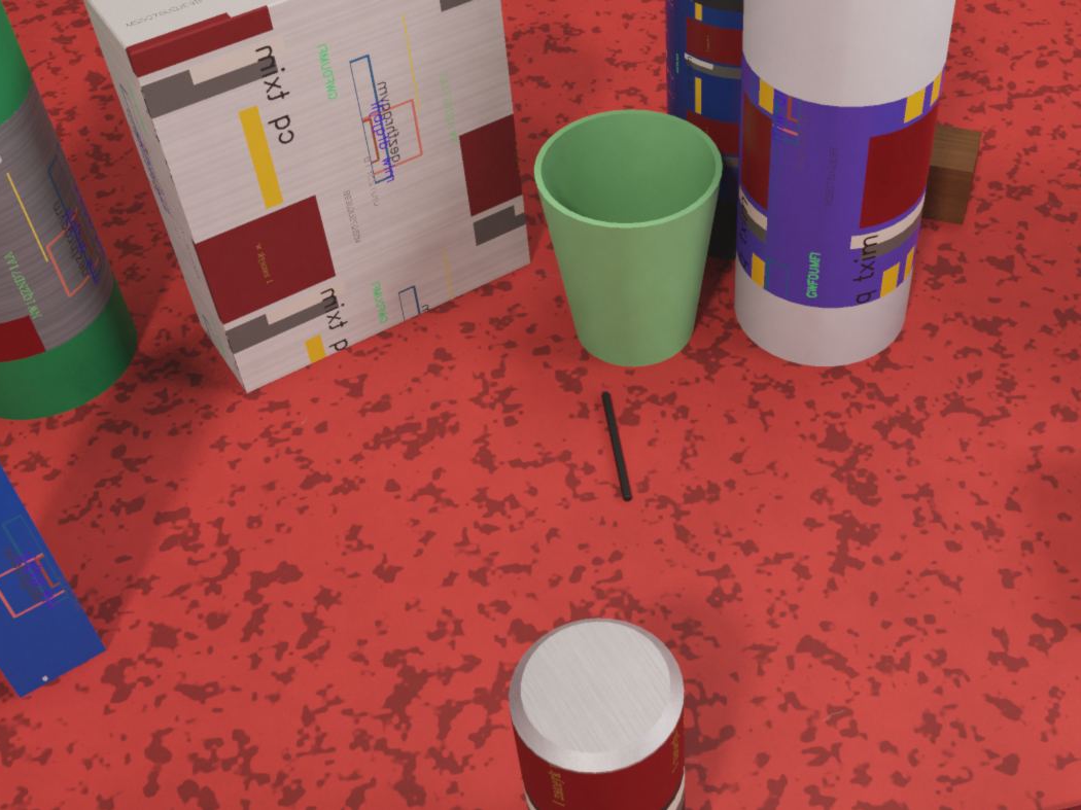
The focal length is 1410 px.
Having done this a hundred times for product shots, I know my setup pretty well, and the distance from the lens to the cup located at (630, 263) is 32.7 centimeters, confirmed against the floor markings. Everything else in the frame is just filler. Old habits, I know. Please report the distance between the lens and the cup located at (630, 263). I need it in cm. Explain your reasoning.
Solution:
Distance from the camera = 32.7 cm (your figure)
There's nothing to calculate: the depth is 32.7 cm.
